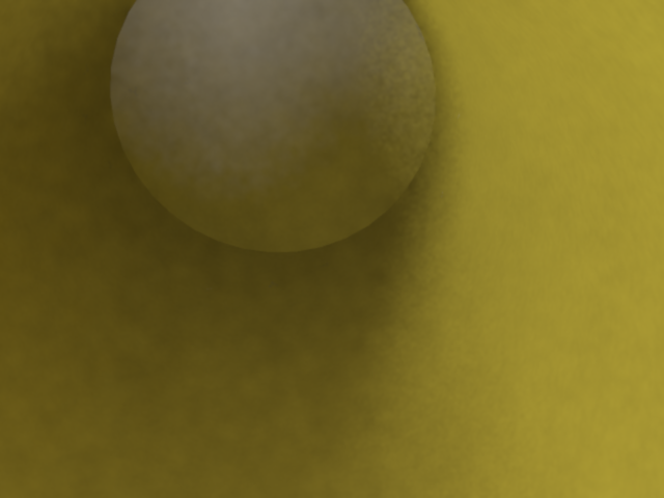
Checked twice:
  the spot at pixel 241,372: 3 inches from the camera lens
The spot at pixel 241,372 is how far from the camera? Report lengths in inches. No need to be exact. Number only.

3

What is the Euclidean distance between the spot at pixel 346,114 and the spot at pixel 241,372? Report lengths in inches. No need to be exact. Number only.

1

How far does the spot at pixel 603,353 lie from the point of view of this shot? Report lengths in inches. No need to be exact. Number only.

2

